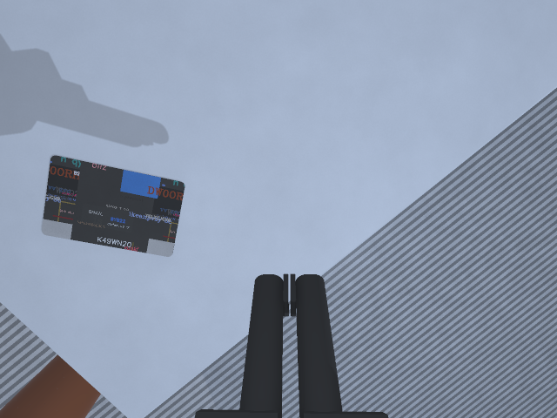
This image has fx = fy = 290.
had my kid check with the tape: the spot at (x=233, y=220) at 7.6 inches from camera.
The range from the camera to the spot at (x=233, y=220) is 7.6 inches.
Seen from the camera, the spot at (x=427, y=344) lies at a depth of 48.3 inches.
